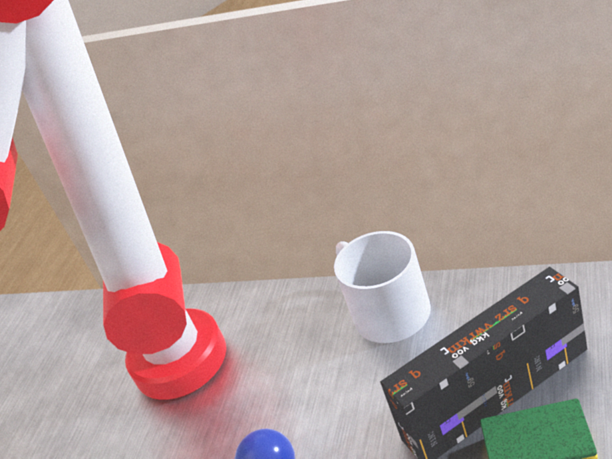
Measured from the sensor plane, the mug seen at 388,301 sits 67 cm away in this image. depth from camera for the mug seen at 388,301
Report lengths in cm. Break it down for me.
Depth ≈ 67.0 cm, as given
Answer: 67.0 cm
